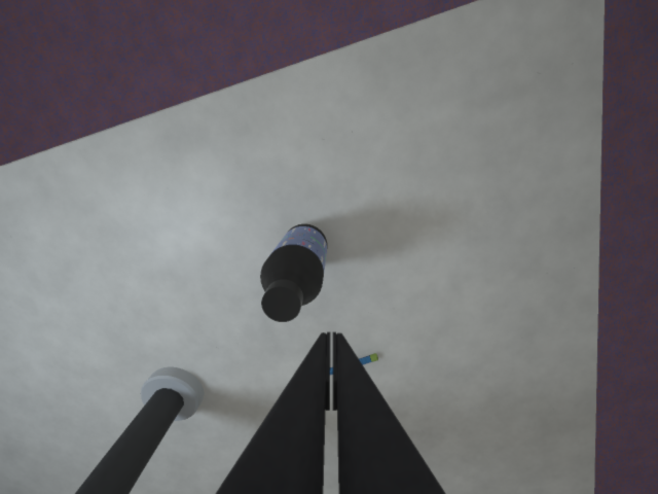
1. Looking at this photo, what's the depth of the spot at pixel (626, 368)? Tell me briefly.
Somewhere near 1.134 meters.
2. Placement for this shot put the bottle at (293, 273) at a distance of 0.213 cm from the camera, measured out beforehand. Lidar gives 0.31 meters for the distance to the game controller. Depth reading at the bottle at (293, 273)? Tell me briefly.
0.213 cm can't be right. It looks like about 0.213 meters.
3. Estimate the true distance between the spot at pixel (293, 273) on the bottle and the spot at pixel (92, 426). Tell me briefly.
About 0.534 meters apart.
